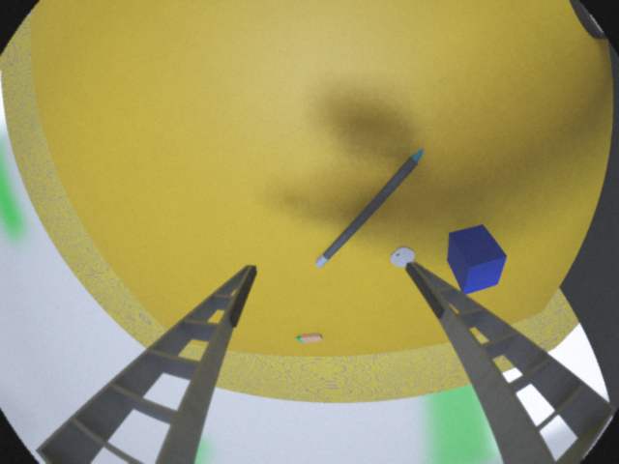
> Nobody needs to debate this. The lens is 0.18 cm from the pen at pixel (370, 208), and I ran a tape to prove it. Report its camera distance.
That 0.18 cm doesn't fit this picture. I'd estimate 0.179 m.
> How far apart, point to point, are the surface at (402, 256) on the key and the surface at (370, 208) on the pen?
Just about 0.07 m.
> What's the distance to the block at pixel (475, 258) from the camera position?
Around 0.153 m.
